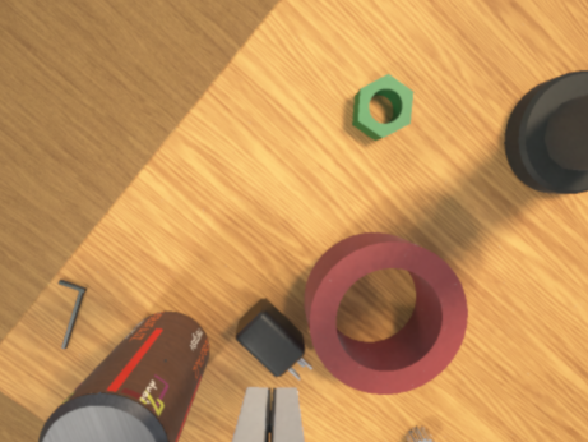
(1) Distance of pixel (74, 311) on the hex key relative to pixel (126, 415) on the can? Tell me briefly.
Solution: Around 148 mm.
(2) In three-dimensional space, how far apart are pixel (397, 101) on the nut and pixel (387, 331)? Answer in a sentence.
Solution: That's roughly 185 mm.
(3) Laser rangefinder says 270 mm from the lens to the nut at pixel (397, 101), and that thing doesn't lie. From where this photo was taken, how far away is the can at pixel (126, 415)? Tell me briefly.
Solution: Depth: 169 mm.
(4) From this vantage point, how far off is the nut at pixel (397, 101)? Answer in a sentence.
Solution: I'll go with the given 270 mm.
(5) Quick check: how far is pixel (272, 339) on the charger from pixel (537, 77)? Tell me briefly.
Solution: Straight line: 287 mm.
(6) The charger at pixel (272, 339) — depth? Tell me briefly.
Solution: 257 mm.
